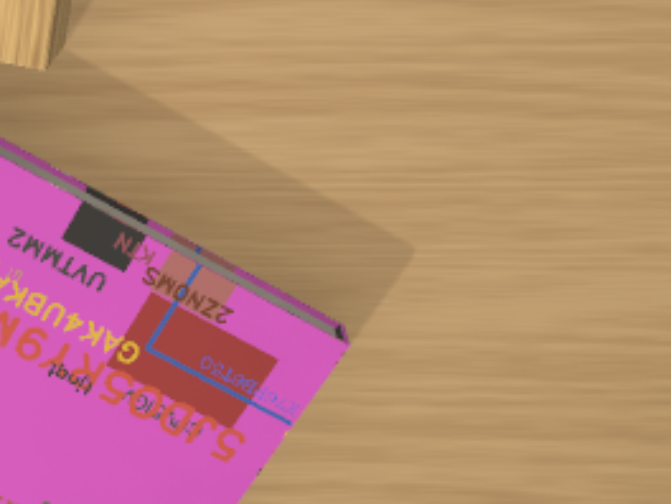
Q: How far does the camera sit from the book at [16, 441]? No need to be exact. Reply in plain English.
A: Around 29 centimetres.
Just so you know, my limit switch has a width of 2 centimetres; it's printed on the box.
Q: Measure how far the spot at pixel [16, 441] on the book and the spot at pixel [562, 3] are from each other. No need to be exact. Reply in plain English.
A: ~20 centimetres
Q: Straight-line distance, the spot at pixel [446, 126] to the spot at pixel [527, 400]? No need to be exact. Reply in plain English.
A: It's about 9 centimetres.
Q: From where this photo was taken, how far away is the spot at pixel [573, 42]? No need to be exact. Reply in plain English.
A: 28 centimetres.
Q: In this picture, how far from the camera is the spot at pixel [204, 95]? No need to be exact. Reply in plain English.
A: Close to 28 centimetres.
